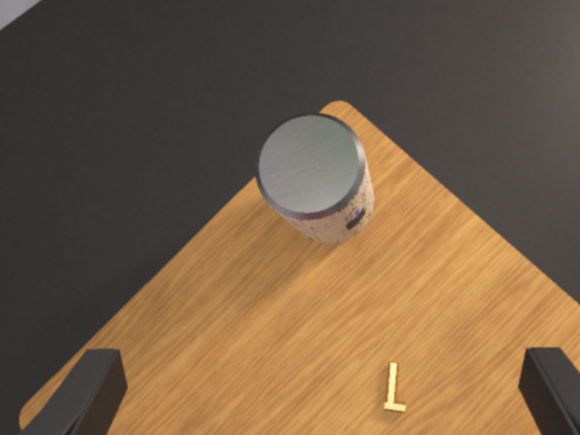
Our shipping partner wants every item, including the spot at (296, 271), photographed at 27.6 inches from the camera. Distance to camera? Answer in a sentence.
That's 16.8 inches.
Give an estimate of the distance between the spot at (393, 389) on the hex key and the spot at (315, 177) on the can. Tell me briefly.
Roughly 7.1 inches in a straight line.
